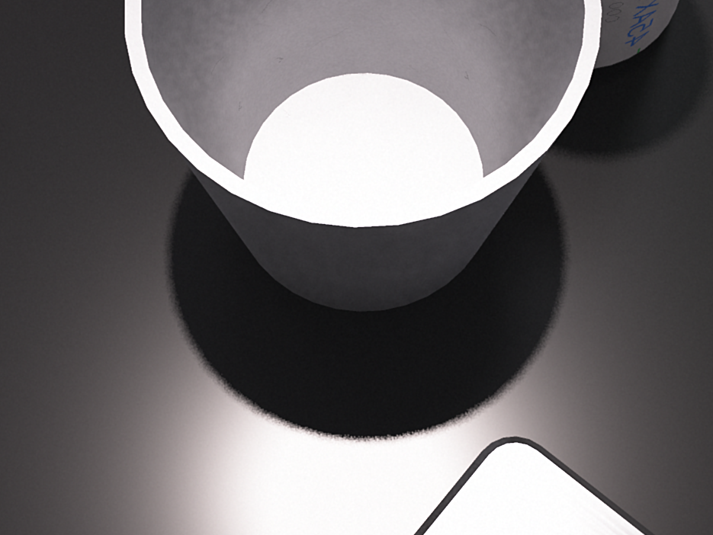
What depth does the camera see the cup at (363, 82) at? 38.8 cm
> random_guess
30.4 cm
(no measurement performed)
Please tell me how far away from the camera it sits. 38.8 cm
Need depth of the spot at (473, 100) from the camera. 37.4 cm
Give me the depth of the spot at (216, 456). 36.1 cm
